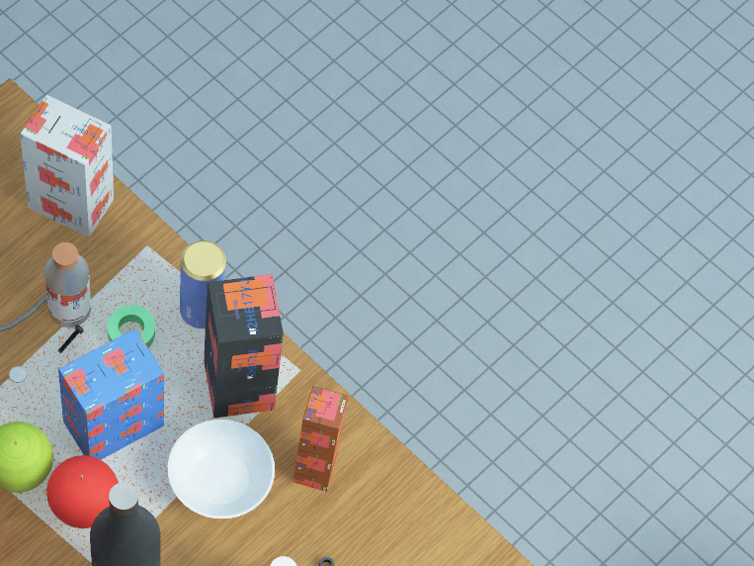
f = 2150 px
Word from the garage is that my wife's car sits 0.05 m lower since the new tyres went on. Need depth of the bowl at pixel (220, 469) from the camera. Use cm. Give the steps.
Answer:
True span: about 12.3 cm
Edges: (168, 469), (274, 469)
Span in pixels = 274 - 168 = 106 px
Depth = focal length * true span / span in pixels = 2150 * 12.3 / 106 = 249.5 cm
